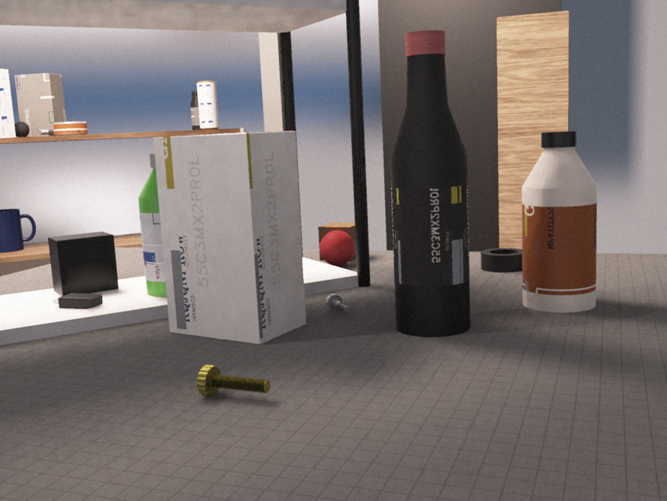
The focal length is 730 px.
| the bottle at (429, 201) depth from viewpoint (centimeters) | 55 |
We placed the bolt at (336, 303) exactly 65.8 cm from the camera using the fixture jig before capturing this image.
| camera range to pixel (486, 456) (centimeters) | 35.7 |
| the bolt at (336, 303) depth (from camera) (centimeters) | 65.8 |
